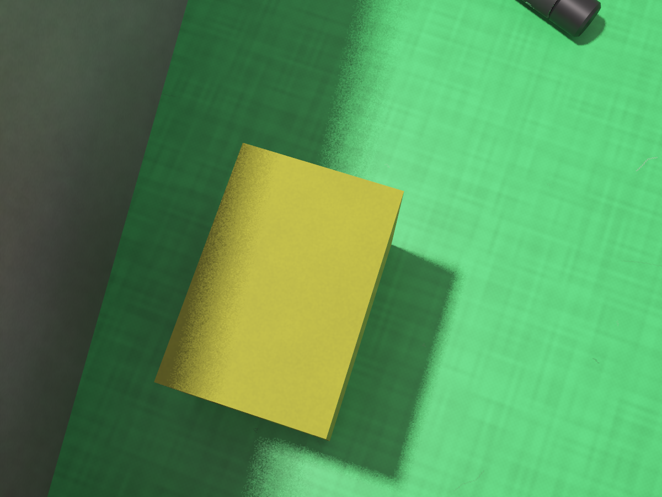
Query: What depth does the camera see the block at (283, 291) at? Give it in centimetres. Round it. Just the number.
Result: 19
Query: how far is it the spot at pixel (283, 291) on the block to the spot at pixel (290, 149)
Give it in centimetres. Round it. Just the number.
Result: 8
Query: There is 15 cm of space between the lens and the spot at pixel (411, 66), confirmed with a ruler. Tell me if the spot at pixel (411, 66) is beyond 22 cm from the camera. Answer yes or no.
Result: No
